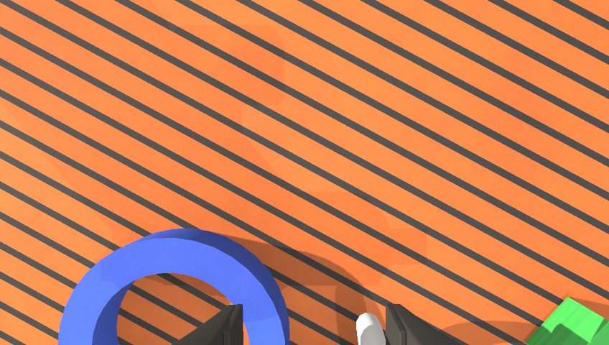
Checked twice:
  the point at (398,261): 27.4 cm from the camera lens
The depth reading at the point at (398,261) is 27.4 cm.
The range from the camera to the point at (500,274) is 27.2 cm.
